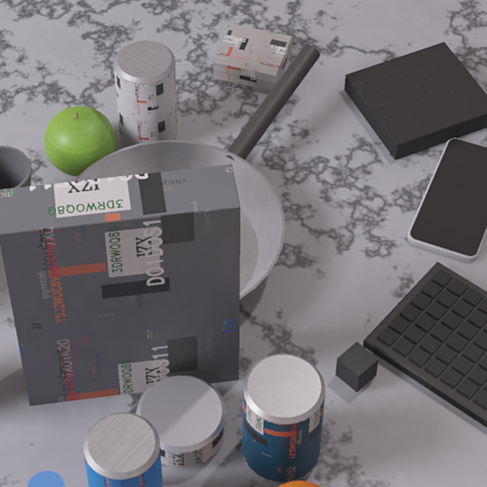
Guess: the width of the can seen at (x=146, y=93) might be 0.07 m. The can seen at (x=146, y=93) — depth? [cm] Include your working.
Real span ≈ 6.3 cm
Endpoints: (117, 95), (175, 90)
Apparent span = √((175 − 117)² + (95 − 90)²) = 58 px
Focal length ≈ 1480 px
Distance = focal length × real span / apparent span = 1480 × 6.3 / 58 = 160.8 cm
